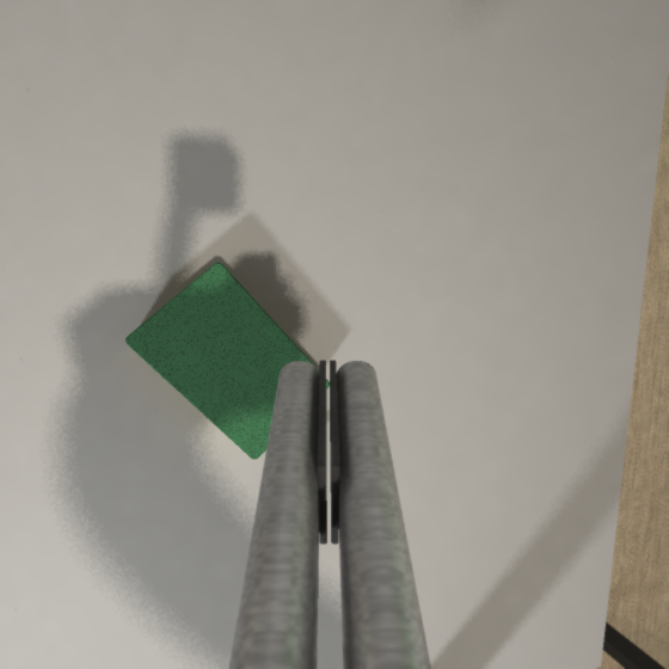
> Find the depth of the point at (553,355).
15 in
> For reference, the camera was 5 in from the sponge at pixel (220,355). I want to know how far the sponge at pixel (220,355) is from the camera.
5 in
